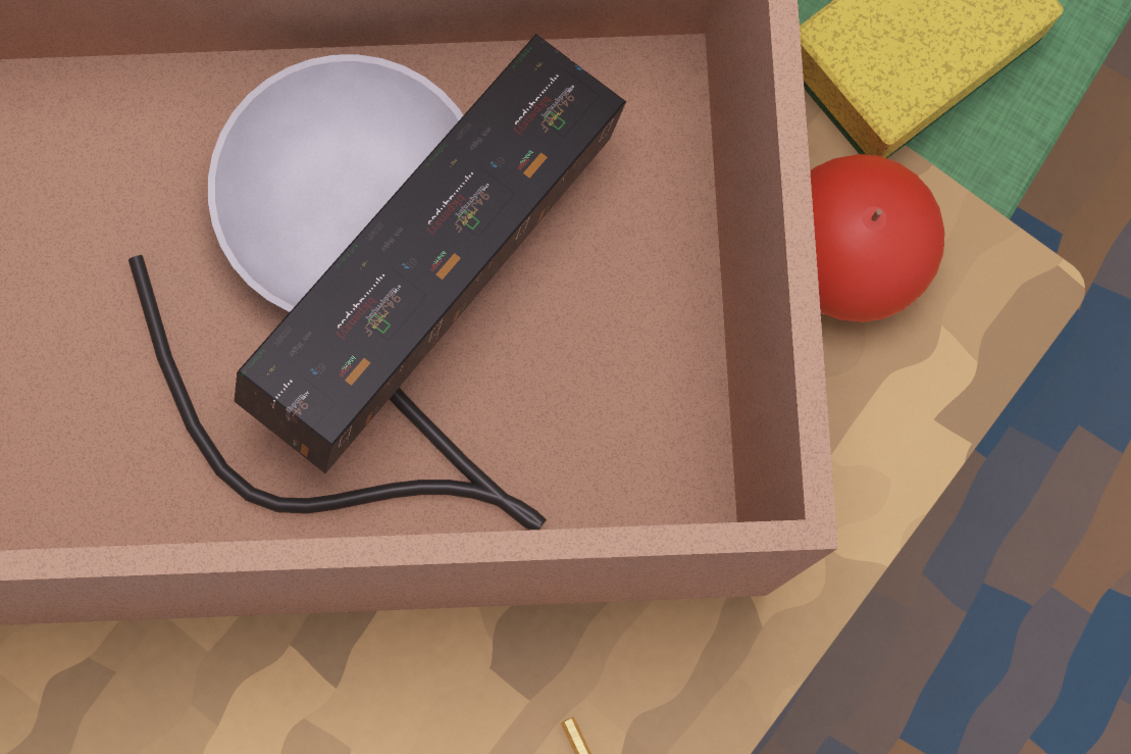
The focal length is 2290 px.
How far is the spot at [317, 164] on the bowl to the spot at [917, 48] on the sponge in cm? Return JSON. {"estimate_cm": 26.2}
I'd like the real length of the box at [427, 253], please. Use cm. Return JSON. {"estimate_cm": 19.8}
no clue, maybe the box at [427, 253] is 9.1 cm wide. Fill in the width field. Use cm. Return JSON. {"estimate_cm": 5.2}
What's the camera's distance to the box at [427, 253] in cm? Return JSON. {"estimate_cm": 91.4}
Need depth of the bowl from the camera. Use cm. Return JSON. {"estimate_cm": 100.1}
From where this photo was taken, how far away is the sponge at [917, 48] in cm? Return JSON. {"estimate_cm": 98}
